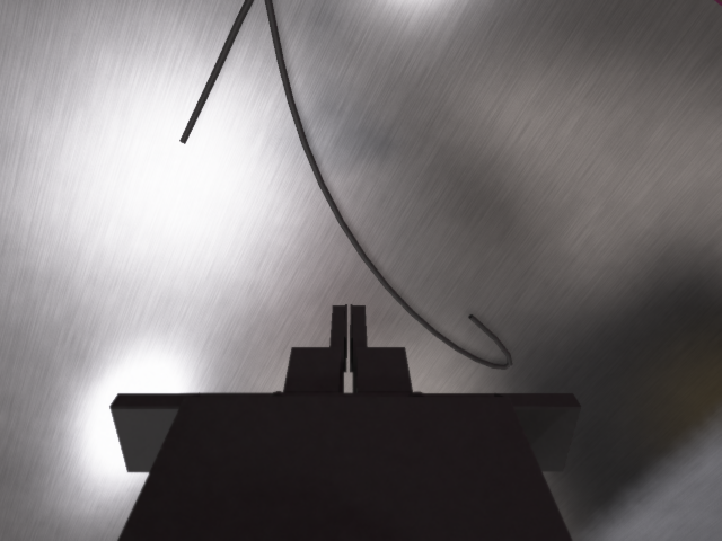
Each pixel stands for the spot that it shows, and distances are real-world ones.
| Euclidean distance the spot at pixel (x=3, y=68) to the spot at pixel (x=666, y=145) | 345 mm |
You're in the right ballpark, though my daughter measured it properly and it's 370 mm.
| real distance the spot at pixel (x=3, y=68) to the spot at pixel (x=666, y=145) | 370 mm |
